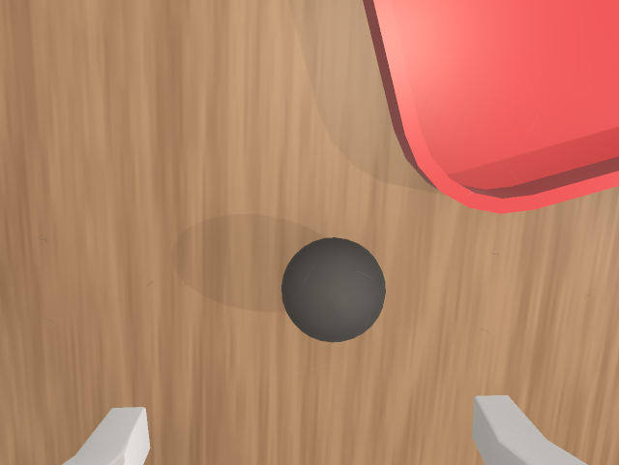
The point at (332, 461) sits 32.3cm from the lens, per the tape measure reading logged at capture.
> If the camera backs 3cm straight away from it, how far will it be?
35.3cm.
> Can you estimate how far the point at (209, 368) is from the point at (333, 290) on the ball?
9.9cm.
